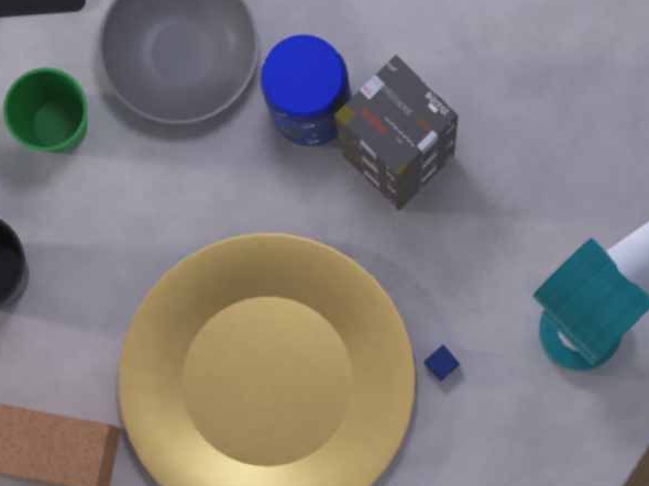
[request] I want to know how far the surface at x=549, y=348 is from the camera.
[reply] 2.12 m
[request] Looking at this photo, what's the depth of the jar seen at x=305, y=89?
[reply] 2.04 m
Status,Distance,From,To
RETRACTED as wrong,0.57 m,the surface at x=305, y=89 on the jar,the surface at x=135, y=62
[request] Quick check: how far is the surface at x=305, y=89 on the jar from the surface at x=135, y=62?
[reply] 0.22 m
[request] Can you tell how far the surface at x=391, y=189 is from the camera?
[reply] 2.08 m
